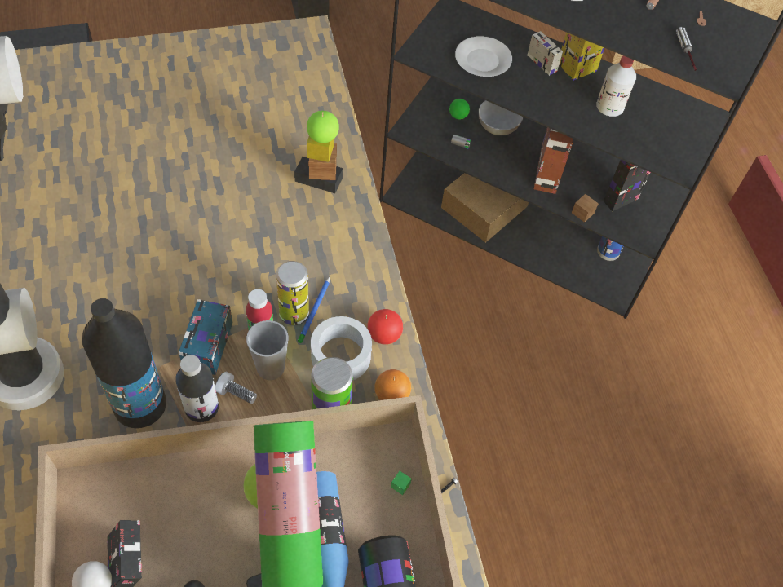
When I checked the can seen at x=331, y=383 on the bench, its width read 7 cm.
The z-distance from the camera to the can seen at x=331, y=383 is 161 cm.
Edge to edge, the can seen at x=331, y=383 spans 7 cm.
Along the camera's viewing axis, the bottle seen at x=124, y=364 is 149 cm out.
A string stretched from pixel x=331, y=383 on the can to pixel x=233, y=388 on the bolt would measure 22 cm.
